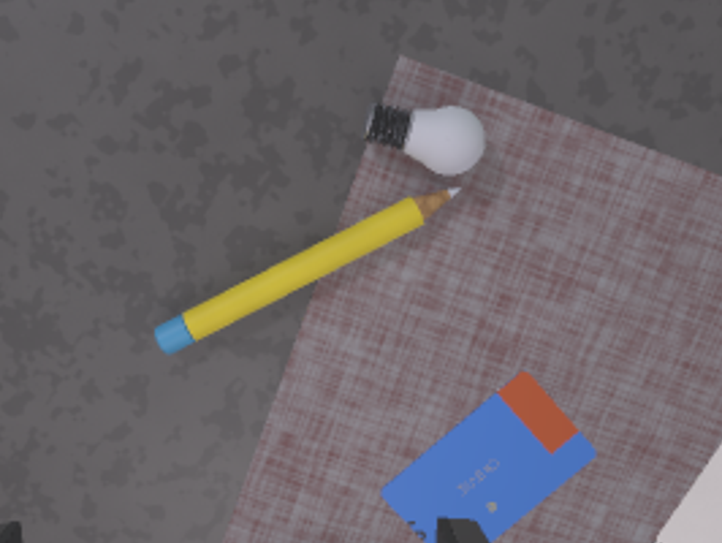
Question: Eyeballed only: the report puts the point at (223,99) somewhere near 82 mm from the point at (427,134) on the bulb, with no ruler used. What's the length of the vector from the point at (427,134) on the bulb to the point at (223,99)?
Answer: 85 mm

